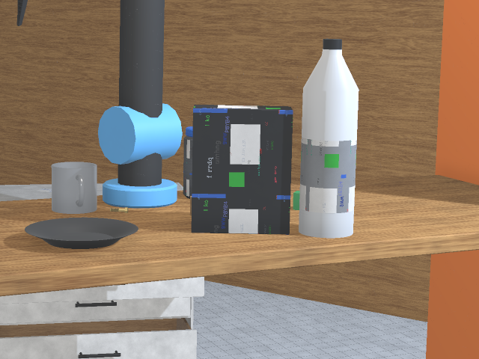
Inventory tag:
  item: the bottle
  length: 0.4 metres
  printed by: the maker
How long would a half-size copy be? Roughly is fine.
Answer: 0.2 metres
